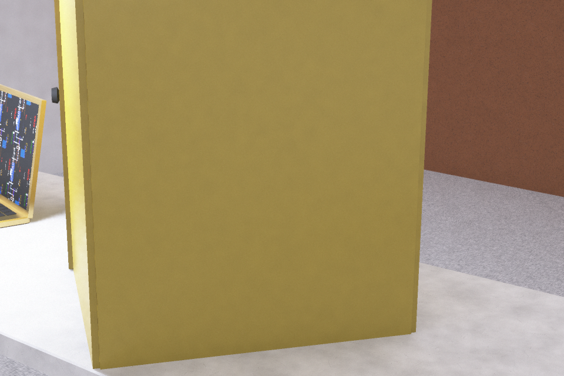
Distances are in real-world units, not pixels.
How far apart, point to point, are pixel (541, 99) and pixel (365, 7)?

I'd say 3953 mm.

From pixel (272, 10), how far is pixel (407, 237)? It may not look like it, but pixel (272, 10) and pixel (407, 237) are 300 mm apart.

You said it's 300 mm.

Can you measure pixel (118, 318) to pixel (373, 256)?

Straight line: 289 mm.

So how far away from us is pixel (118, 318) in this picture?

The camera is 968 mm from pixel (118, 318).

